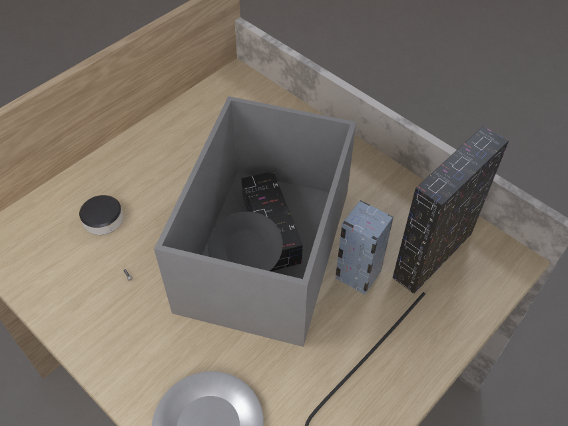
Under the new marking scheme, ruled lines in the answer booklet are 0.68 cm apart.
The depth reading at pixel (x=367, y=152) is 150.1 cm.
